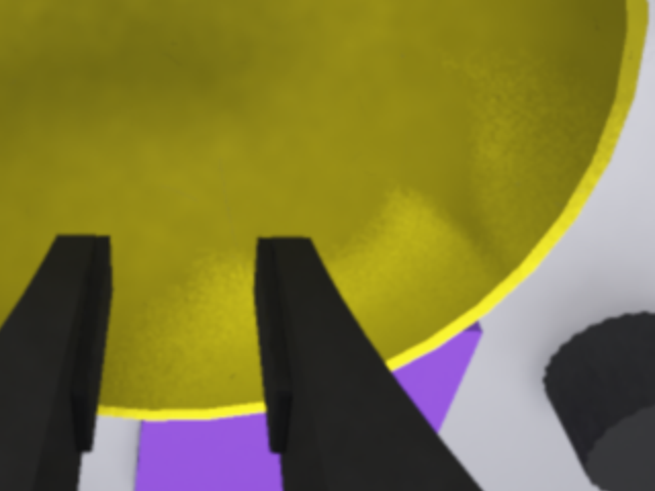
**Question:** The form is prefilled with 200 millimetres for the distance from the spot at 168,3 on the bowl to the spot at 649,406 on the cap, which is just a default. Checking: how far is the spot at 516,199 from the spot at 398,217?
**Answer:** Approximately 27 millimetres

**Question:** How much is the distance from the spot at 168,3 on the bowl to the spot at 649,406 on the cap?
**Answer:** Approximately 162 millimetres

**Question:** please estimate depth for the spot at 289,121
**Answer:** Approximately 177 millimetres

